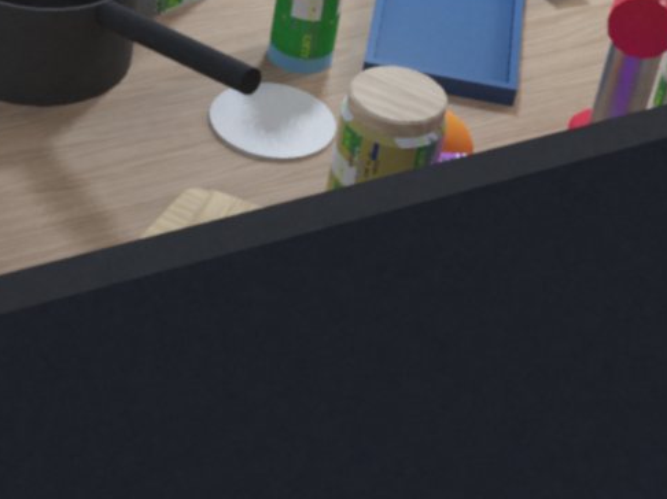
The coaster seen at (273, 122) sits 161 cm from the camera.
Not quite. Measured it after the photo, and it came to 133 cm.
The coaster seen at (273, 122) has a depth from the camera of 133 cm.
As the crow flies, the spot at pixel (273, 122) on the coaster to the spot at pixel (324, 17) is 9 cm.
